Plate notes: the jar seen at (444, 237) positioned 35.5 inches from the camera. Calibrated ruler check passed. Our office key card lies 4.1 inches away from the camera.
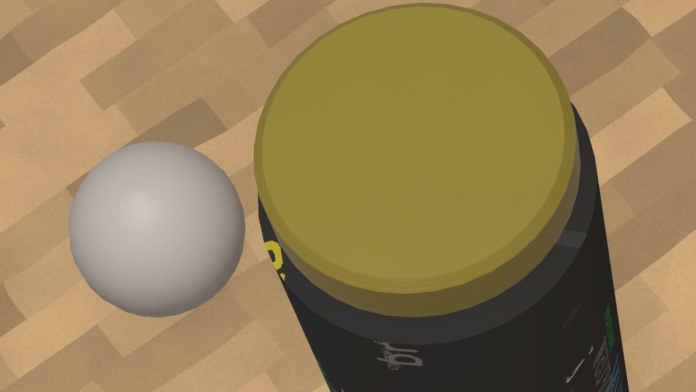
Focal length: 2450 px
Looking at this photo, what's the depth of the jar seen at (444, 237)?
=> The camera sees the jar seen at (444, 237) at a depth of 35.5 inches.
